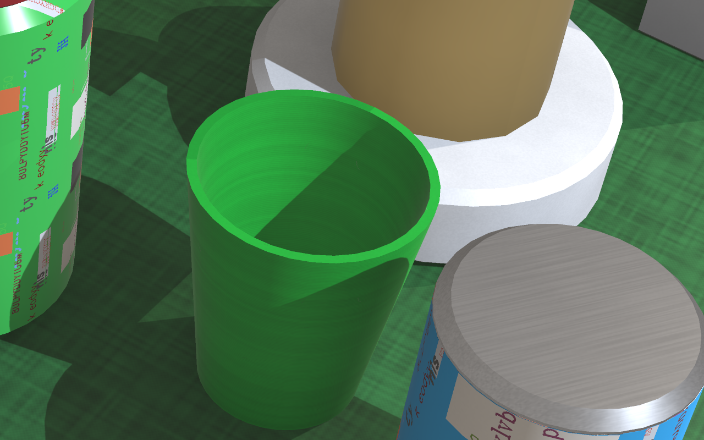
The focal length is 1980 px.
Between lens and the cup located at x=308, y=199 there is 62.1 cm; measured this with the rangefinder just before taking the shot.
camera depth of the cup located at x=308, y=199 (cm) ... 62.1
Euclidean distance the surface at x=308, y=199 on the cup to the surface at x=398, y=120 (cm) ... 6.3
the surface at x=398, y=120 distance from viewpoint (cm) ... 67
